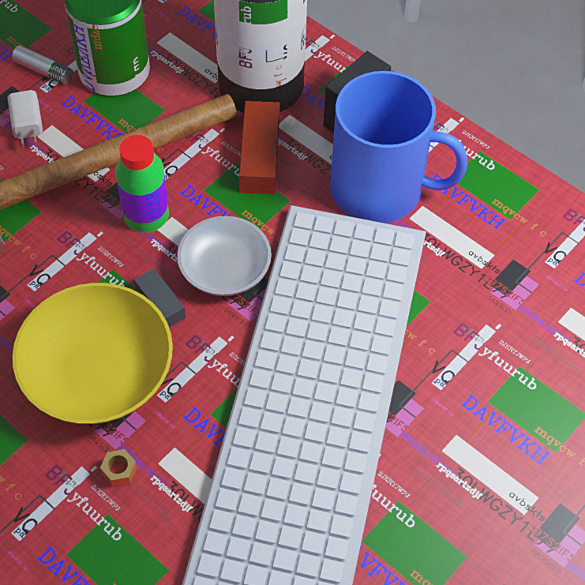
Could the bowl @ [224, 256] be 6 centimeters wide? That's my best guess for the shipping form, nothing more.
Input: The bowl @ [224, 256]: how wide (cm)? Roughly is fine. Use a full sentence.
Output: The bowl @ [224, 256] measures 9 centimeters across.
